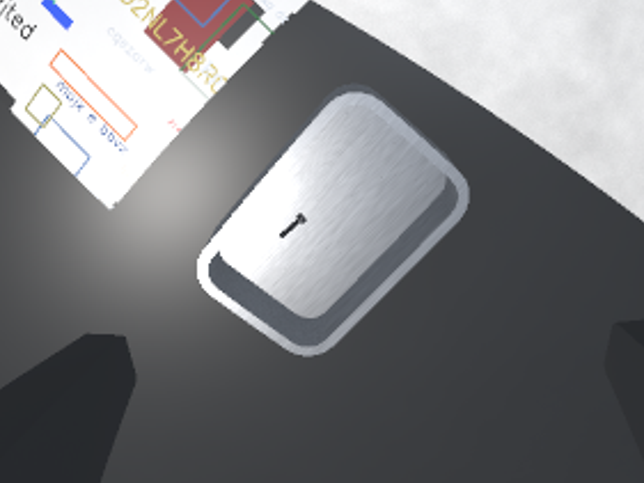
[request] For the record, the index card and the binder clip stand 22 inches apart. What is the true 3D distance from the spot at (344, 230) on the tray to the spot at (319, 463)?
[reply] Straight line: 7 inches.
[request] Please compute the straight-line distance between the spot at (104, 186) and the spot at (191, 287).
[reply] I get 3 inches.
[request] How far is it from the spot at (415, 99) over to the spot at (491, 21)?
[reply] Roughly 2.2 inches in a straight line.
